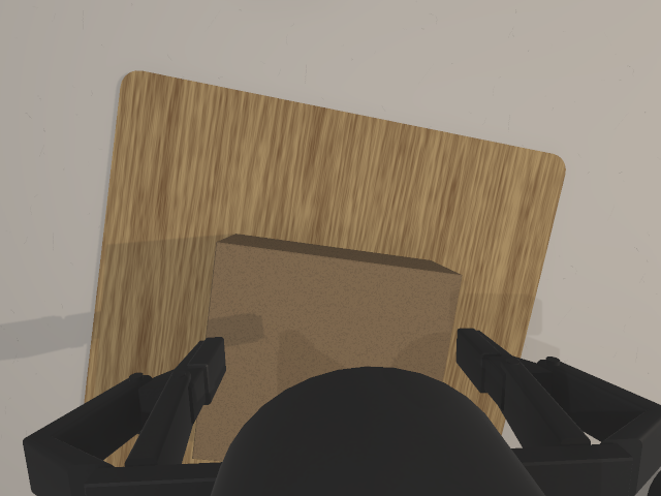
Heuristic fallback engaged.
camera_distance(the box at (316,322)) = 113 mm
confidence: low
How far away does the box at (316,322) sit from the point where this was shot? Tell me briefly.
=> The camera is separated from the box at (316,322) by 246 mm.
